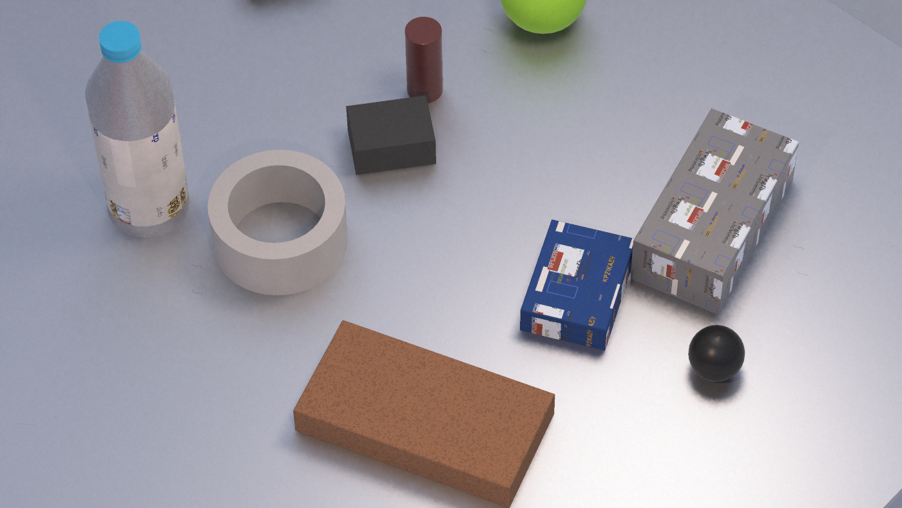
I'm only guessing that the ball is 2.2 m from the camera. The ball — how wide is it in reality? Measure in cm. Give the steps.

Depth ≈ 194.1 cm
Opposite edges: (696, 333), (736, 373)
Size in pixels = √((736 − 696)² + (373 − 333)²) = 57 px
Focal length ≈ 2580 px
Physical size = depth × size in pixels / focal length = 194.1 × 57 / 2580 = 4.3 cm
